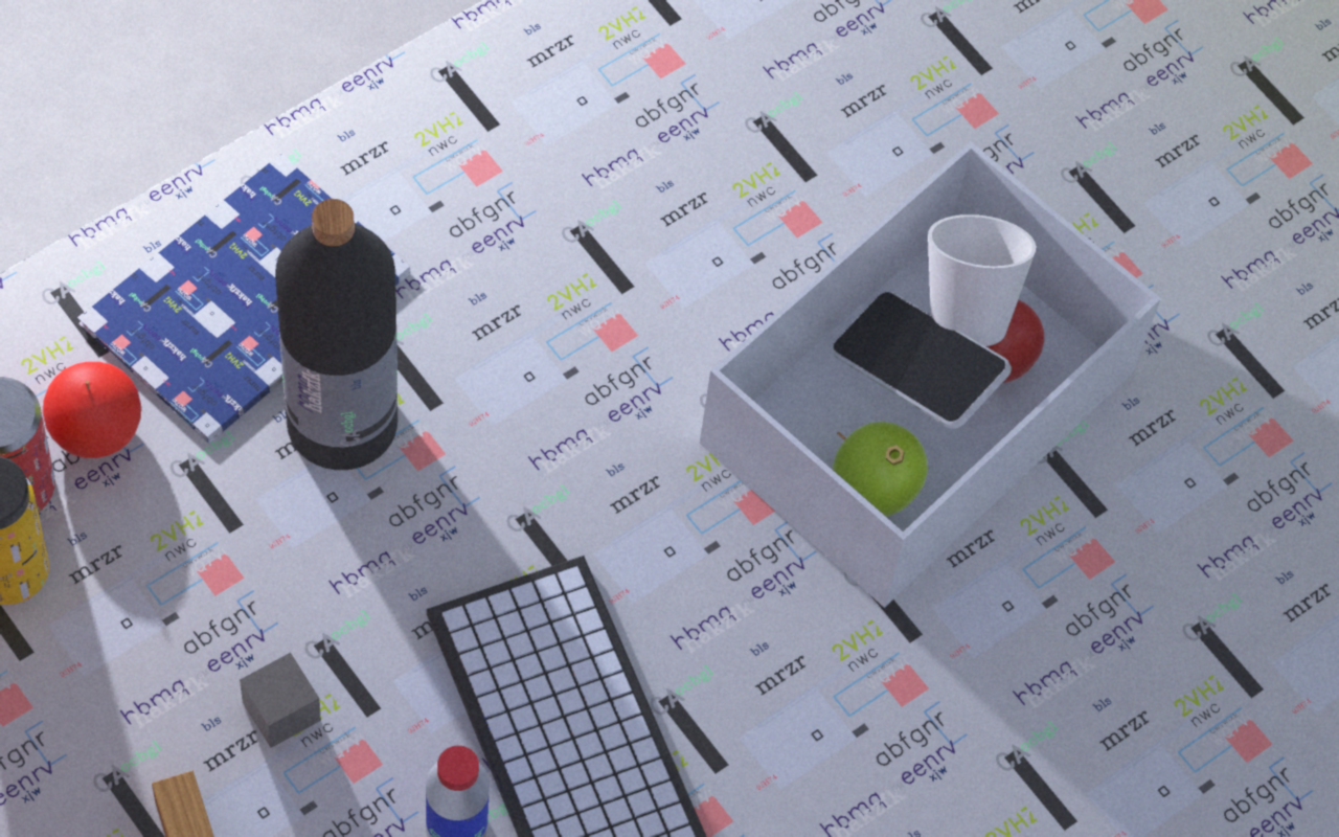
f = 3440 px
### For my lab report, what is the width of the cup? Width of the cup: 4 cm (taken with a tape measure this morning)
4 cm

